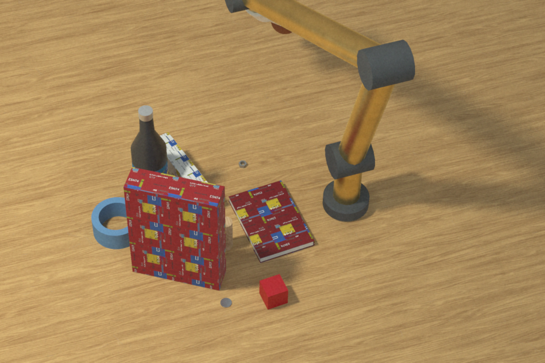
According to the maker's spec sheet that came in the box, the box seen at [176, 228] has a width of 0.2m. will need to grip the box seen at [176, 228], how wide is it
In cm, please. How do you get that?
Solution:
Actual size: about 20.0 cm (from the question)
So the width is 20.0 cm.
